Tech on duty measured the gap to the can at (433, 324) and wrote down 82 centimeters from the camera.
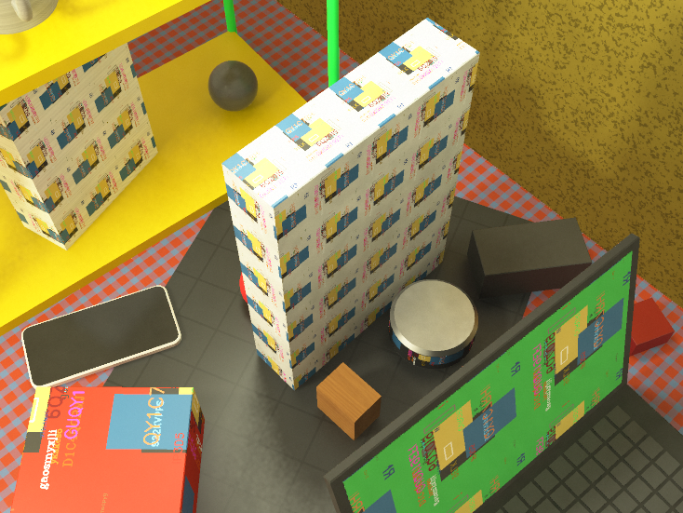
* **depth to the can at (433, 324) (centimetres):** 82
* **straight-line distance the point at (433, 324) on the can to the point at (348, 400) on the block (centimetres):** 11.6
